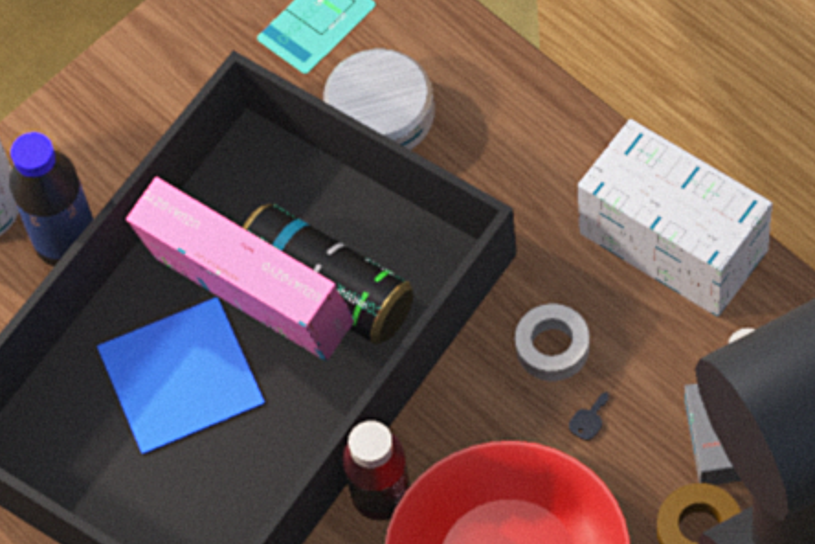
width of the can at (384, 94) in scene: 0.09m
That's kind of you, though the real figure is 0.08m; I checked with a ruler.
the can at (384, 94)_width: 0.08m
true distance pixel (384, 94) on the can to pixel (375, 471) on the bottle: 0.31m
